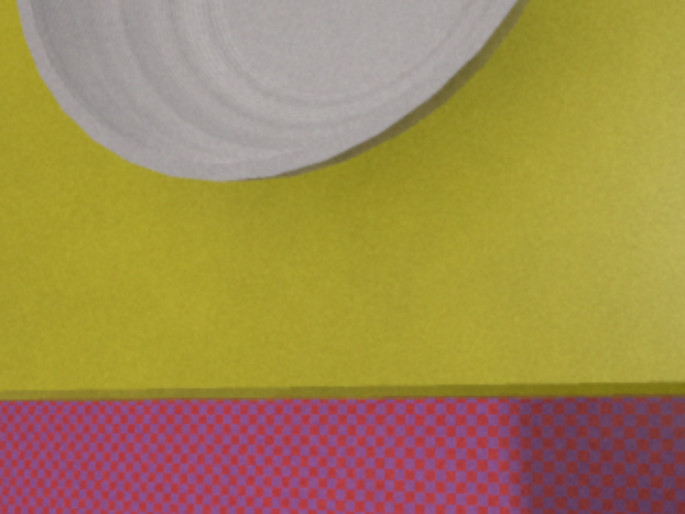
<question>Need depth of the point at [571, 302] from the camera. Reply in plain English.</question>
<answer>Seen from the camera, the point at [571, 302] lies at a depth of 14 cm.</answer>
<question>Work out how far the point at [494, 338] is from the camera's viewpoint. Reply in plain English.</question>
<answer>The range from the camera to the point at [494, 338] is 15 cm.</answer>
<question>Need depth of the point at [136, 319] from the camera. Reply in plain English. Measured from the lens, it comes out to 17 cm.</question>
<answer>The range from the camera to the point at [136, 319] is 17 cm.</answer>
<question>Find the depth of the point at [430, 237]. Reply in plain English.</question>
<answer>The depth at the point at [430, 237] is 14 cm.</answer>
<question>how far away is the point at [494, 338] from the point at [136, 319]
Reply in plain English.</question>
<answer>The segment joining the point at [136, 319] and the point at [494, 338] has a length of 8 cm.</answer>
